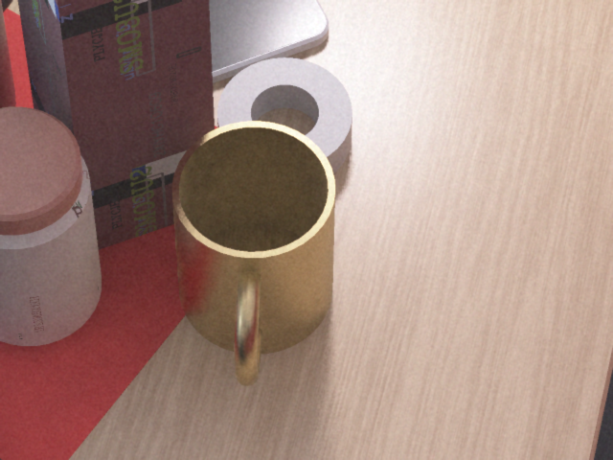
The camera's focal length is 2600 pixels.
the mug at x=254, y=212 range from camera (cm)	119
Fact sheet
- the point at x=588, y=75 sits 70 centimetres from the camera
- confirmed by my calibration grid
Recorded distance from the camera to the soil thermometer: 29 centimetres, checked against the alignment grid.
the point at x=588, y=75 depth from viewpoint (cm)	70
